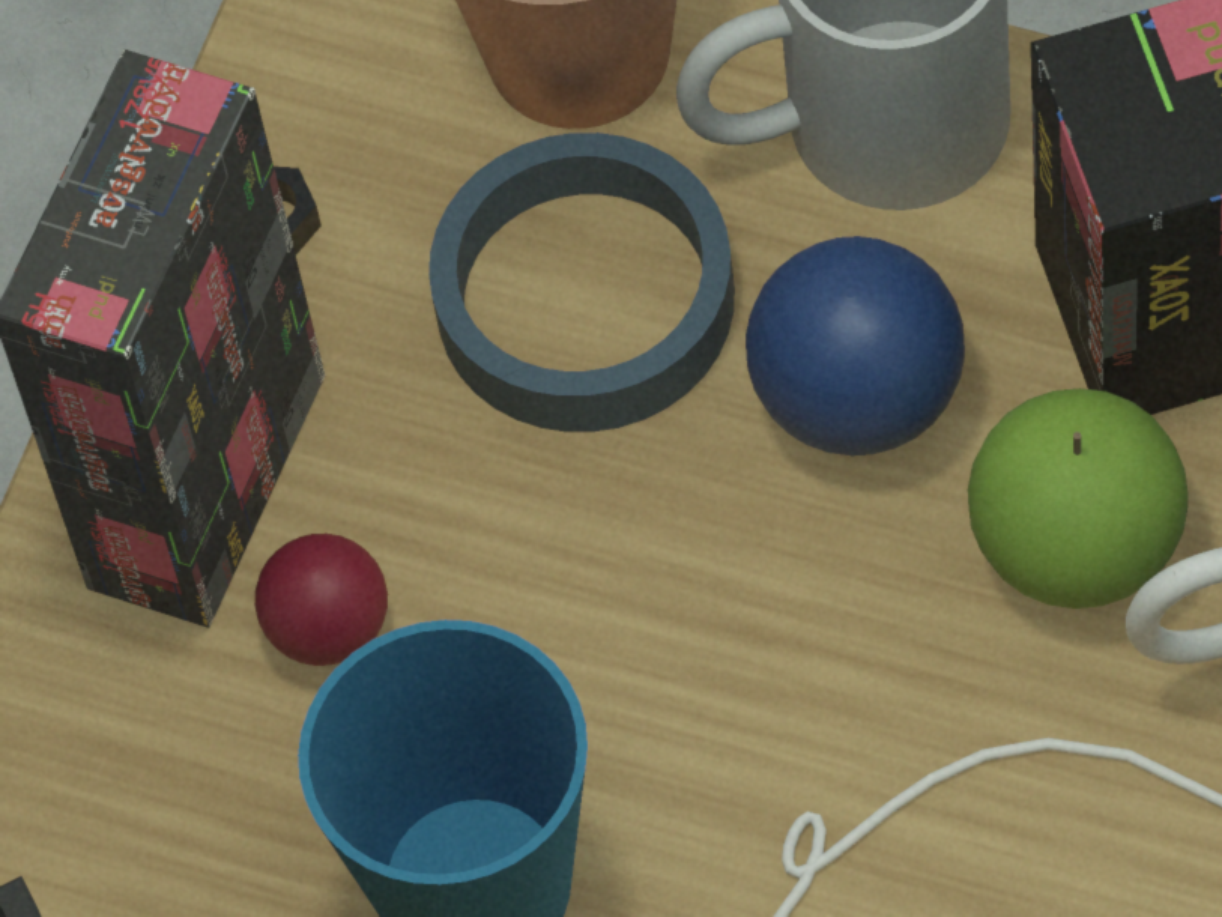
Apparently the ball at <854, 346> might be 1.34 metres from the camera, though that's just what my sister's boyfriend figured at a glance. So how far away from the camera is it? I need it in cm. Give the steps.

True size ≈ 6.6 cm
Edges: (746, 345), (964, 345)
Apparent size = 964 - 746 = 218 px
Focal length ≈ 5930 px
Distance from the camera = focal length * true size / apparent size = 5930 * 6.6 / 218 = 179.5 cm
